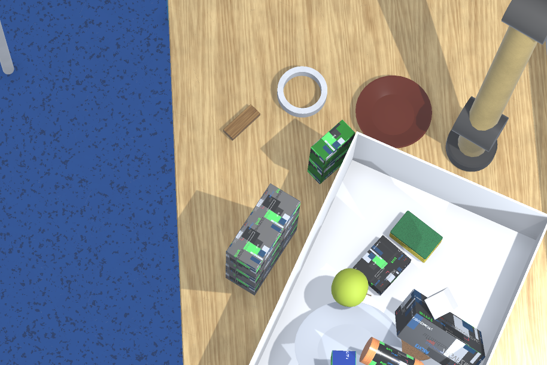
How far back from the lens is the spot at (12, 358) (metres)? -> 4.75 metres
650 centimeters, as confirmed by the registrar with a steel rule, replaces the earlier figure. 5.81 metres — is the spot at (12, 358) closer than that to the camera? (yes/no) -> no
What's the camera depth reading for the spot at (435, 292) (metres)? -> 5.33 metres
